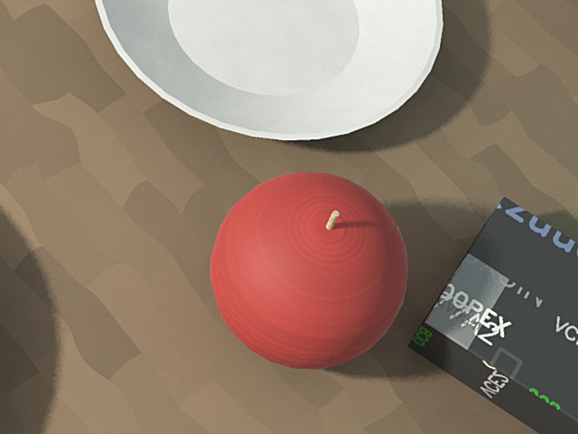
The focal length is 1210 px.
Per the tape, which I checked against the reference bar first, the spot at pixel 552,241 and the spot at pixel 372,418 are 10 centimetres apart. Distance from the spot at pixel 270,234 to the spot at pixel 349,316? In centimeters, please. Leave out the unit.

3.8

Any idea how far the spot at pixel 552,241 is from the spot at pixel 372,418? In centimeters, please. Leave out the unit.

10

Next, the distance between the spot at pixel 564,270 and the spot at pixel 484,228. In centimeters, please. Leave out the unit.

3.5

